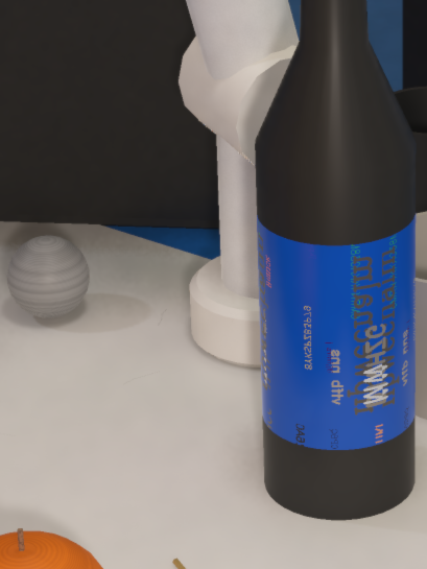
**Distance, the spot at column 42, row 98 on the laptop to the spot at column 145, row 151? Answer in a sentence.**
It comes to 71 mm.

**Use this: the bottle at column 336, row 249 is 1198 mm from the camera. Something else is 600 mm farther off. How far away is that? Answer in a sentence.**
It works out to 1798 mm.

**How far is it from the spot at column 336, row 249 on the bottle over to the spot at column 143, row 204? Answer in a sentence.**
I get 403 mm.

